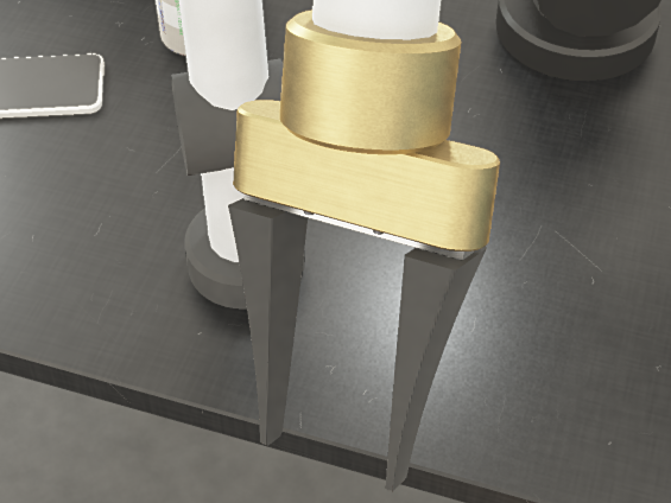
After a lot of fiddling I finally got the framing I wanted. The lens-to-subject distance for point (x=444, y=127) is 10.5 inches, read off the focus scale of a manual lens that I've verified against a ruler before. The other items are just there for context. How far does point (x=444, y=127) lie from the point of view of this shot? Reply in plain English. The depth is 10.5 inches.
